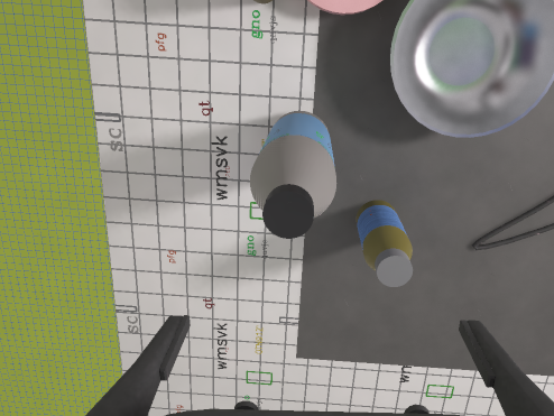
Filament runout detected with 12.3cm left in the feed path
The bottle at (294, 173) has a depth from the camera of 26.3cm.
